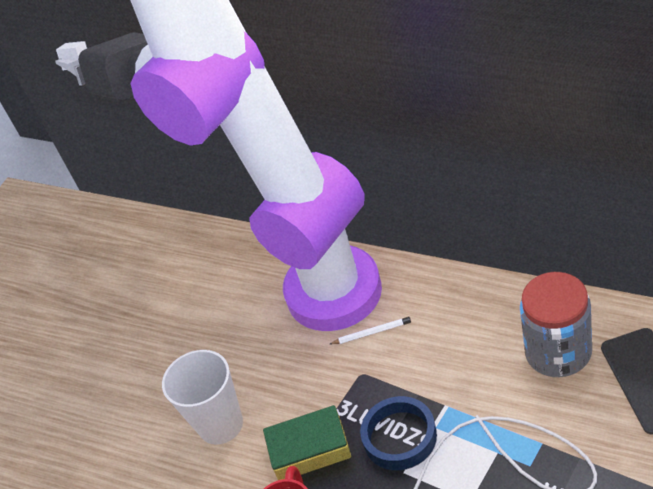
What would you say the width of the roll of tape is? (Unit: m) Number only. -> 0.09
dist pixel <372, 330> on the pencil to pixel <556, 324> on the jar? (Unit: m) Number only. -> 0.29
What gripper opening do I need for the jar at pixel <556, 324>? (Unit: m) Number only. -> 0.08
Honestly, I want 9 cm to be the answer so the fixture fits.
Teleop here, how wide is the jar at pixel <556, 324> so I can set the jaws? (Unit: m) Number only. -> 0.08
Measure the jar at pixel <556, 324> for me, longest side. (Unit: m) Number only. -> 0.14
